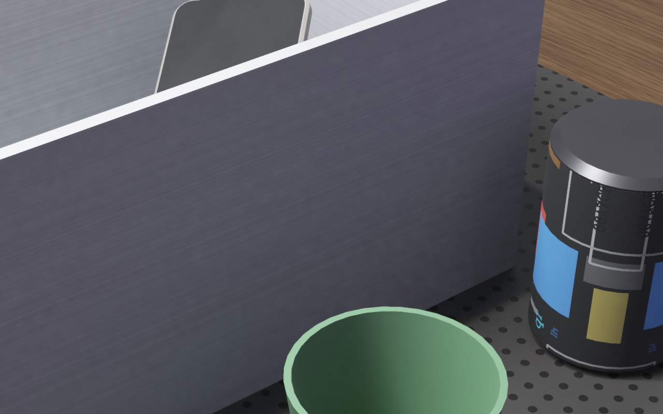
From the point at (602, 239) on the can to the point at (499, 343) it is 8.9 centimeters.
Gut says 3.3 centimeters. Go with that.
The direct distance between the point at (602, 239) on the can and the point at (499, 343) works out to 8.9 centimeters.
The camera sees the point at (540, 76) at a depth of 97 centimeters.
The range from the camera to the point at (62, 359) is 63.8 centimeters.
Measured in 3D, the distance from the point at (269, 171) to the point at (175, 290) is 6.3 centimeters.
